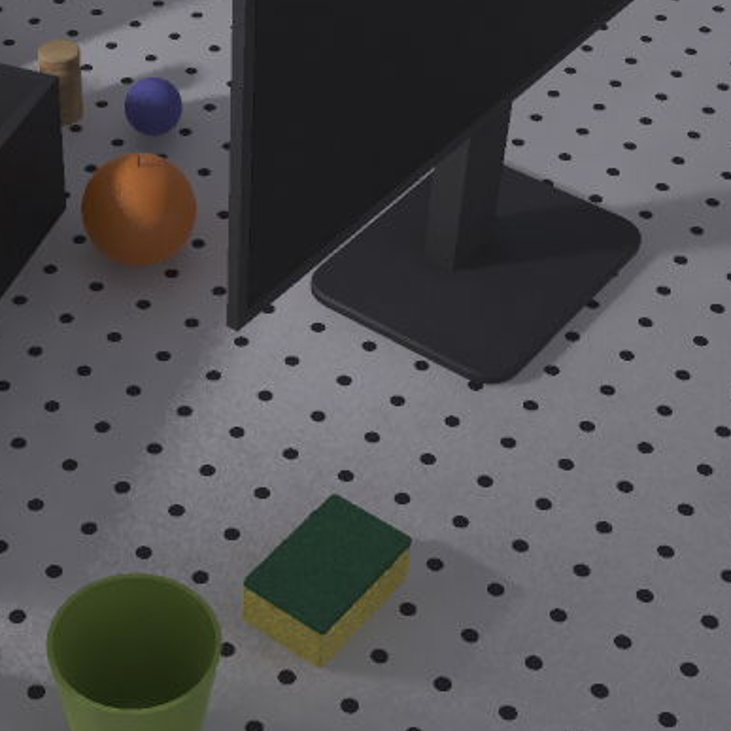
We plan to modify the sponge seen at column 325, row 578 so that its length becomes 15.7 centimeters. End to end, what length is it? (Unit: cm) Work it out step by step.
Depth ≈ 100.3 cm
Opposite edges: (270, 637), (380, 520)
Span in the image = √((380 − 270)² + (637 − 520)²) = 161 px
Focal length ≈ 1690 px
Actual span = depth × span in the image / focal length = 100.3 × 161 / 1690 = 9.6 cm
